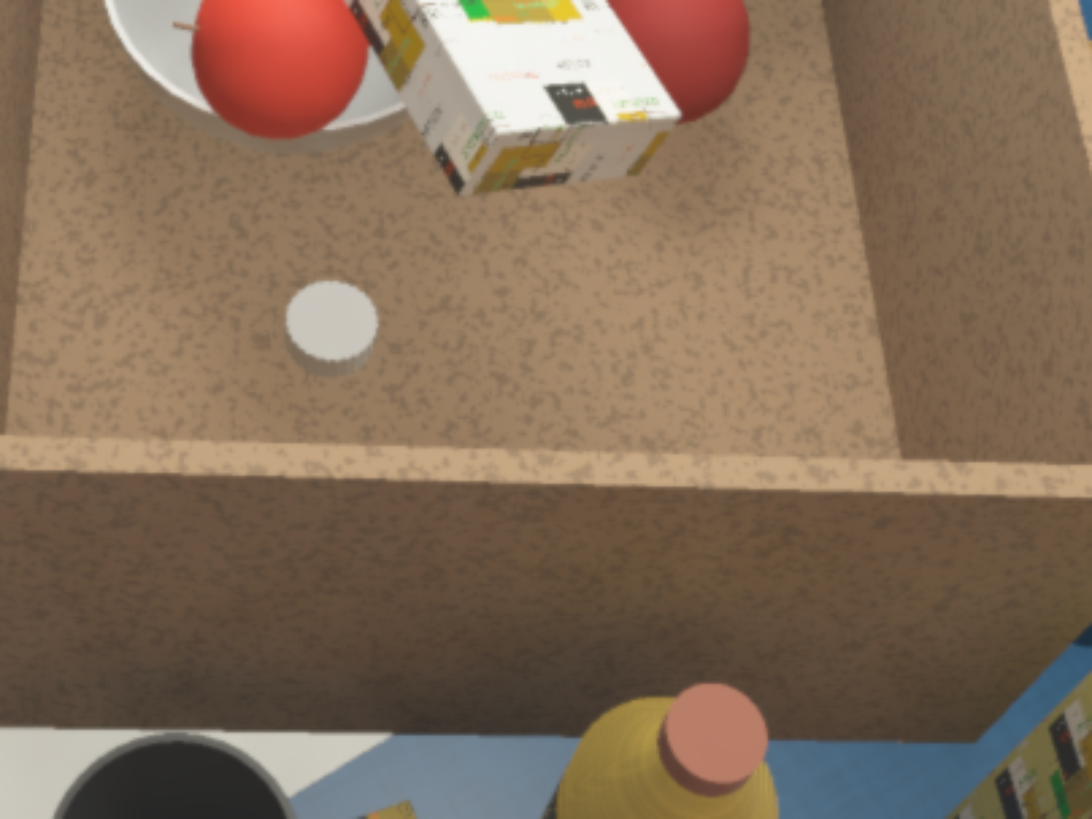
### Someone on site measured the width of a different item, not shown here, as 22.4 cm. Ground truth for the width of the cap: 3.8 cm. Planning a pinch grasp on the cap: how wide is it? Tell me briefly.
3.8 cm wide.

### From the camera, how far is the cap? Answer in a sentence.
That's 87.9 cm.

